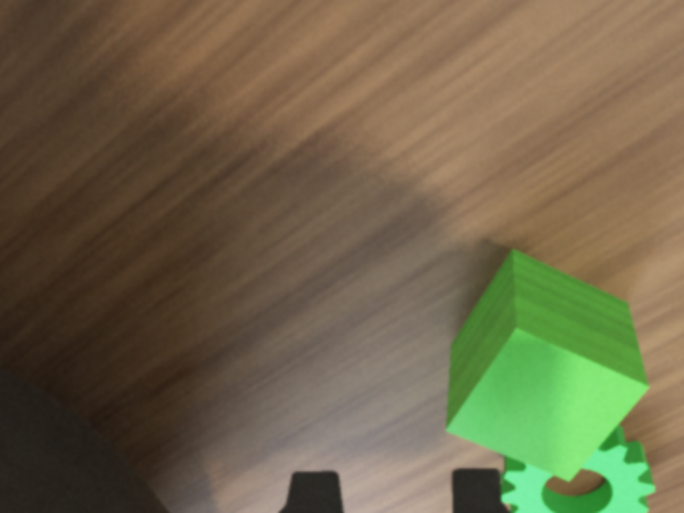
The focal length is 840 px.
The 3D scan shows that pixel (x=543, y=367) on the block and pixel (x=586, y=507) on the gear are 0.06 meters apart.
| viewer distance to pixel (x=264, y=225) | 0.15 meters |
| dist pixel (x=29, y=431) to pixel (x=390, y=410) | 0.07 meters |
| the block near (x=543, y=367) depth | 0.13 meters |
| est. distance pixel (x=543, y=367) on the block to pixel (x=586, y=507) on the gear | 0.06 meters |
